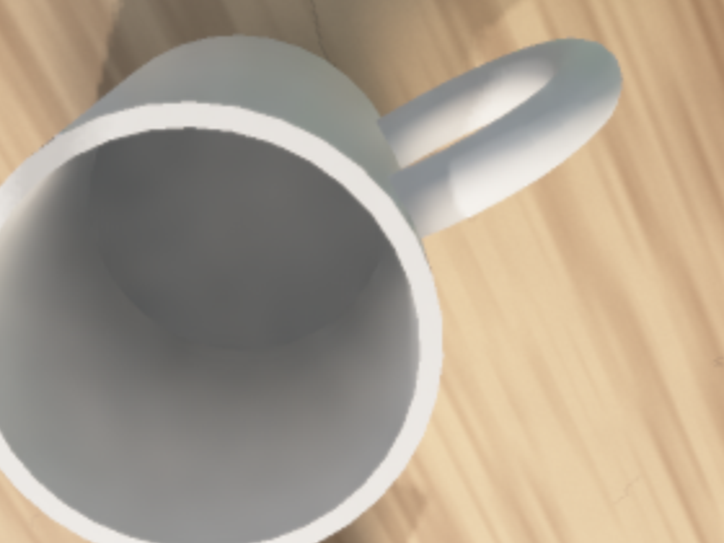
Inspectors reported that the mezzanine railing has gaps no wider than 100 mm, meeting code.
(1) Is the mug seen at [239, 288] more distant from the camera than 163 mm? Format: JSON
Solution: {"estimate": true}
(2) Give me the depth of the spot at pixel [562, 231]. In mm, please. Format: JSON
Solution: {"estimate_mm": 241}
